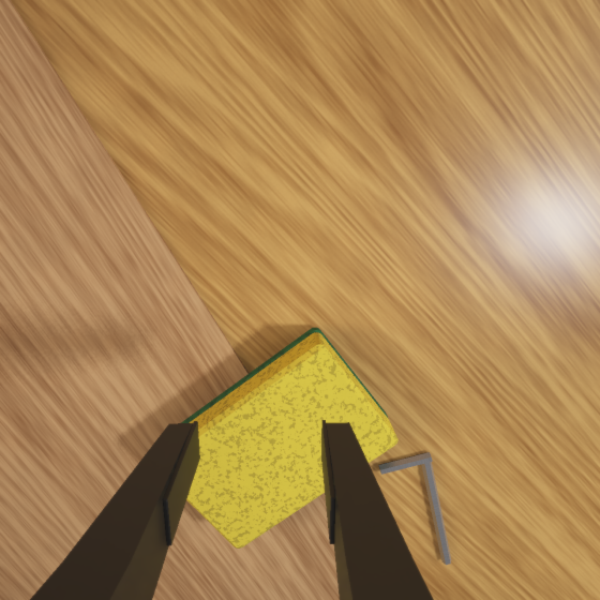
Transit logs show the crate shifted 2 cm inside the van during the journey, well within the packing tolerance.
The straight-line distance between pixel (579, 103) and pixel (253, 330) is 17 cm.
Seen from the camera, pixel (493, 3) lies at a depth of 18 cm.
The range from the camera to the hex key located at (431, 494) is 24 cm.
